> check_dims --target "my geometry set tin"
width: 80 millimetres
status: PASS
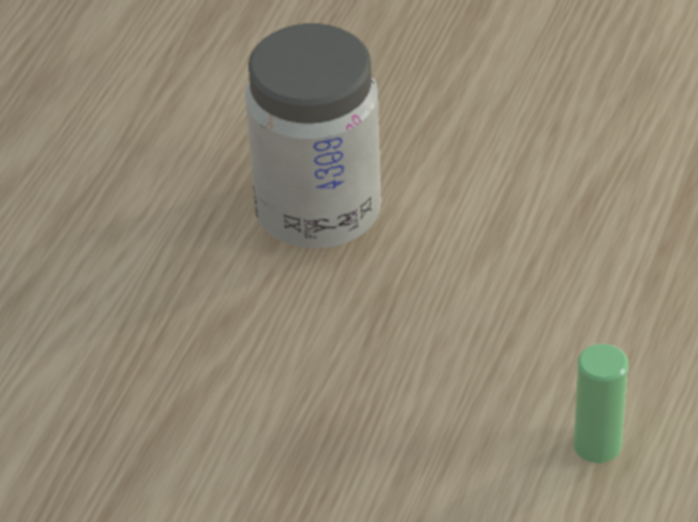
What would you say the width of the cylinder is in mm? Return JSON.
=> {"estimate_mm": 21}
